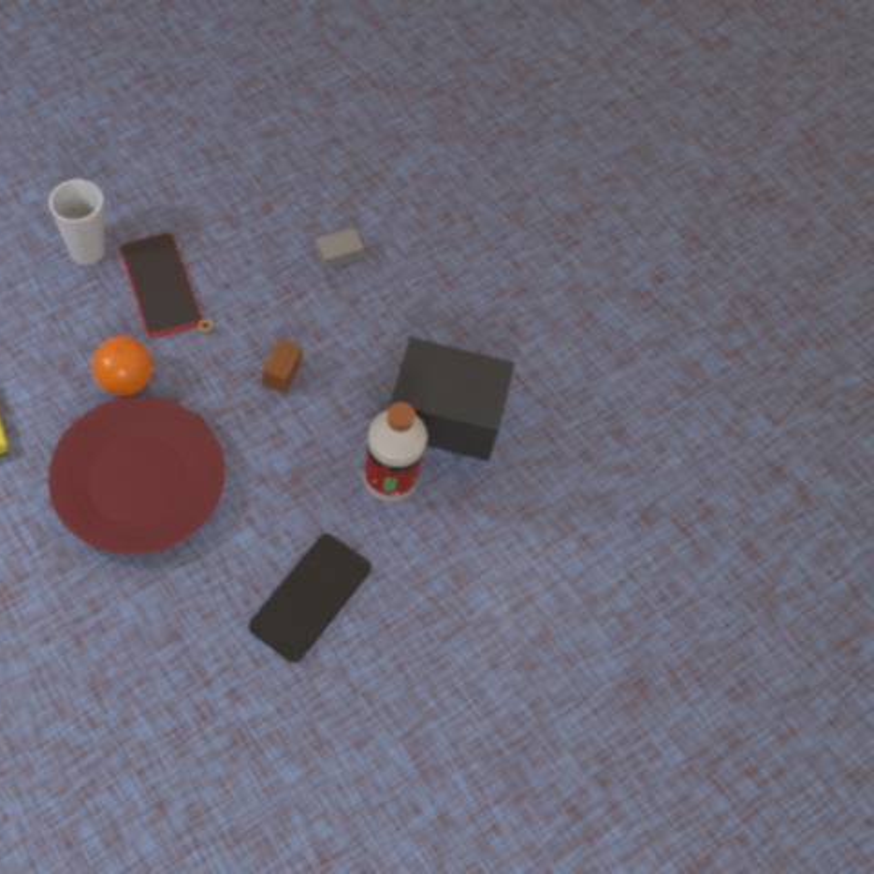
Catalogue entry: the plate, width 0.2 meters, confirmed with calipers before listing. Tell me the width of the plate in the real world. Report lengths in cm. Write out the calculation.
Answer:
Actual size = 20.0 cm (given)
Answer: 20.0 cm
